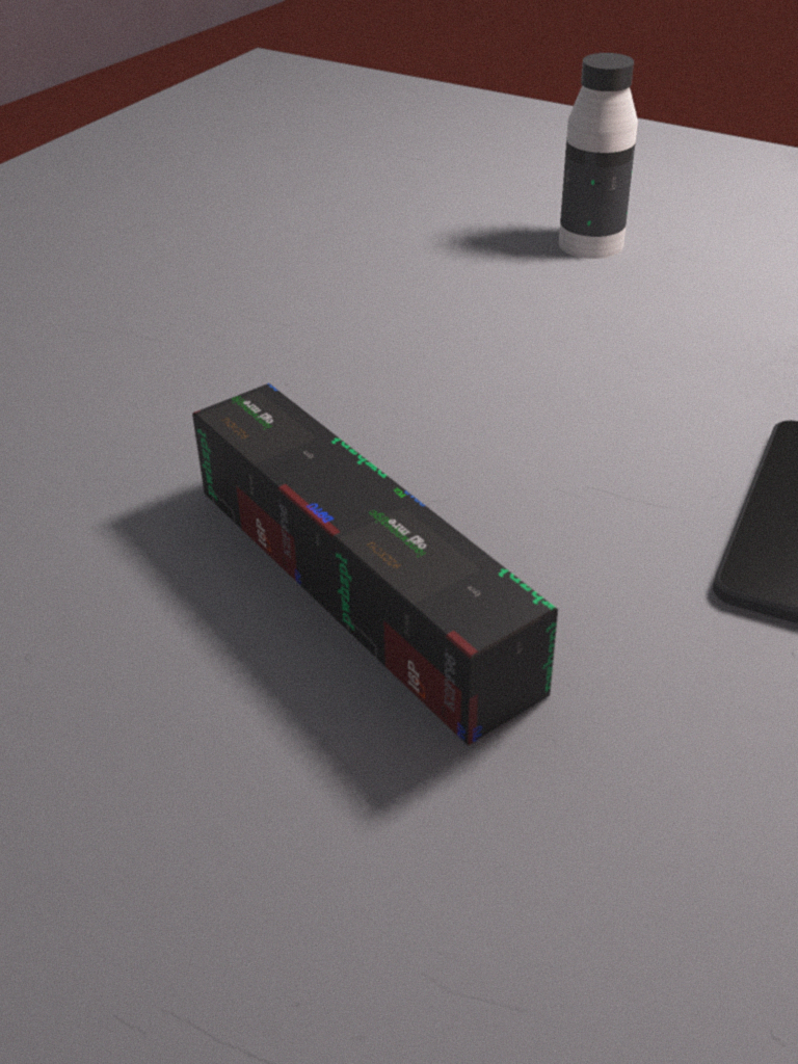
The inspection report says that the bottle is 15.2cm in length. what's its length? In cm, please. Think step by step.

Physical size = 15.2 cm (from the question)
No estimate is needed, so the answer is 15.2 cm.
